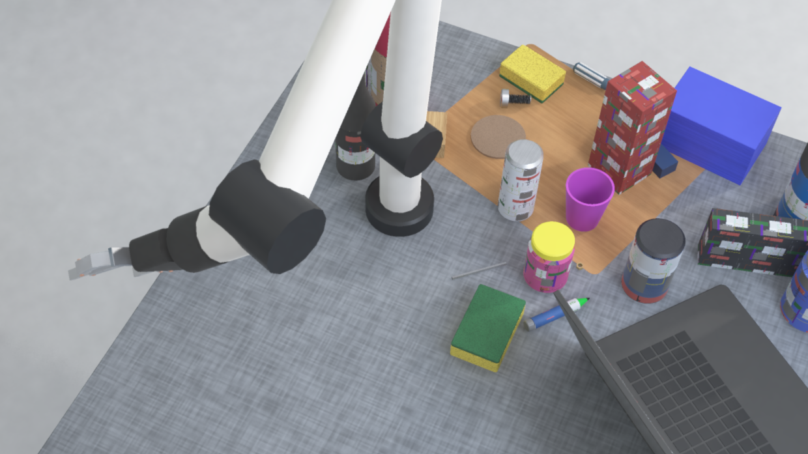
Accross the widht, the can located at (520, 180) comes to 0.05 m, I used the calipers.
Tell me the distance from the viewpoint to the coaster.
1.83 m

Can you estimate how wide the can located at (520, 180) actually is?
0.05 m

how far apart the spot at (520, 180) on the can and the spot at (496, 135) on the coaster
0.19 m

